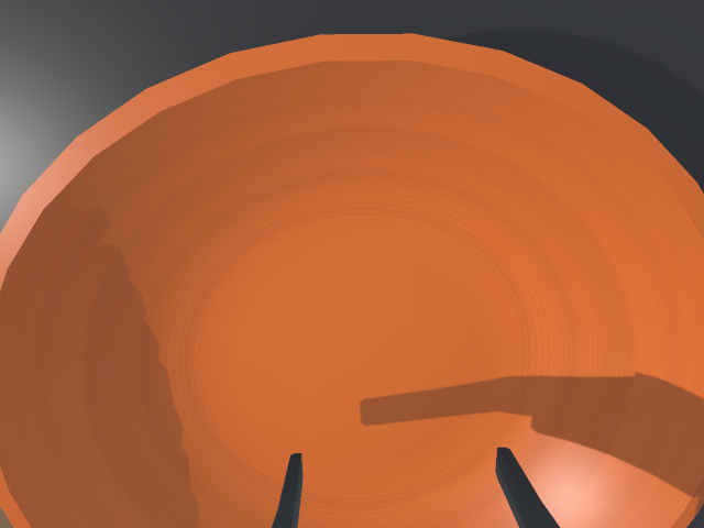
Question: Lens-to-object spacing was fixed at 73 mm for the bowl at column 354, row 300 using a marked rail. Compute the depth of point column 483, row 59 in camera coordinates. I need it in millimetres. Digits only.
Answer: 43

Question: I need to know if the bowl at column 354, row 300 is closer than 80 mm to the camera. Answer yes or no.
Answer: yes

